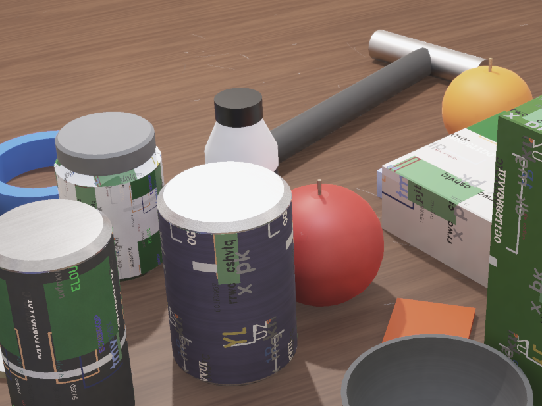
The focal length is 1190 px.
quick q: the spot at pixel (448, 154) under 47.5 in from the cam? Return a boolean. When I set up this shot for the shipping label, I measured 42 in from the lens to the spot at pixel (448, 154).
true
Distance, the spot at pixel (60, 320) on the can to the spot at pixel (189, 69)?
26.4 in
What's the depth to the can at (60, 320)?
31.1 in
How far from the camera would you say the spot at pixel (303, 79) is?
54.3 in
